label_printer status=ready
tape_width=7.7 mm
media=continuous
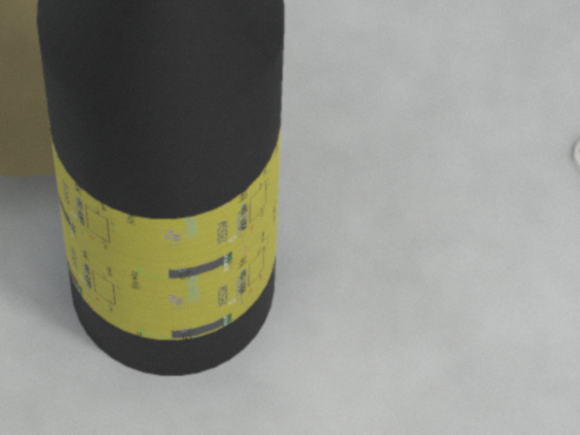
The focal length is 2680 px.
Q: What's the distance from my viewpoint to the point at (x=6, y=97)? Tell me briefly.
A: Approximately 1188 mm.
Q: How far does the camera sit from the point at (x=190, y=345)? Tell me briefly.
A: Its depth is about 1109 mm.
